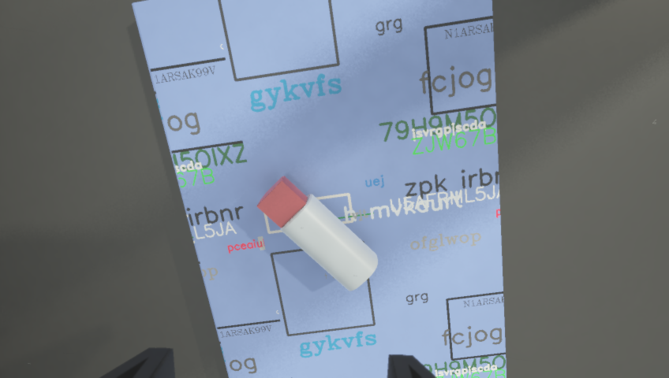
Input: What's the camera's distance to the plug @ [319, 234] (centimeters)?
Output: ~16.6 cm
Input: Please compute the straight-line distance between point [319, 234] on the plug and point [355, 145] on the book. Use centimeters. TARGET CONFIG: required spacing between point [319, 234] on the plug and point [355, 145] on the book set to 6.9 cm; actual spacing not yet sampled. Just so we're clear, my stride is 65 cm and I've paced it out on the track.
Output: ~4.1 cm
